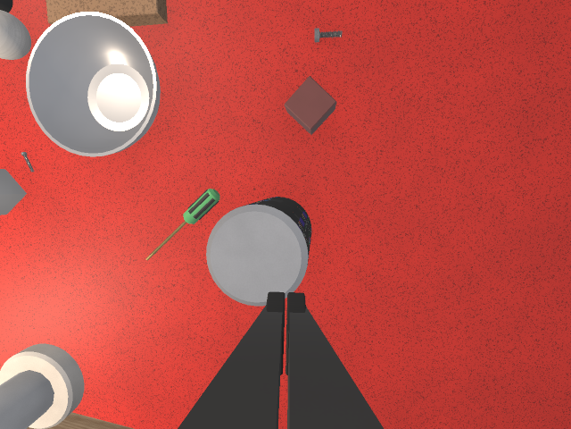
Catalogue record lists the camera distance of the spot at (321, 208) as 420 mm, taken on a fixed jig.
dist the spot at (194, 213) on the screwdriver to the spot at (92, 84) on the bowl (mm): 225
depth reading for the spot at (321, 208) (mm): 420
